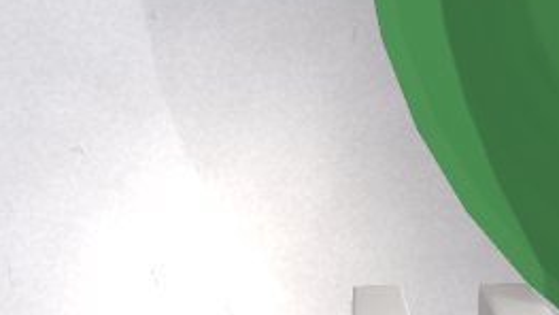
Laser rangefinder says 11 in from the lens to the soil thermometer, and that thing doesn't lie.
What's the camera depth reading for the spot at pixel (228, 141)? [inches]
4.9
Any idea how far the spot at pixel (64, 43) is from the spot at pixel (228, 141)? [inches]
1.2
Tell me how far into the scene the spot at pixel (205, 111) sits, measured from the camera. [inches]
4.9
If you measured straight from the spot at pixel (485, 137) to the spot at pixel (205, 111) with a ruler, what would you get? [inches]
1.8
